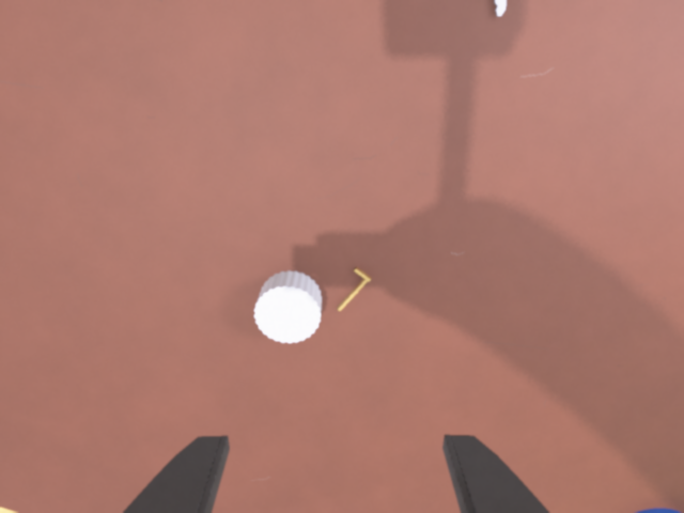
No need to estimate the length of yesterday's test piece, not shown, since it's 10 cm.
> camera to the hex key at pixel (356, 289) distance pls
29.3 cm
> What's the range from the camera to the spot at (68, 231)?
27.7 cm
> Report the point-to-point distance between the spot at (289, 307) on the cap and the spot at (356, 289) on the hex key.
5 cm
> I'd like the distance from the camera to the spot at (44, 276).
29 cm
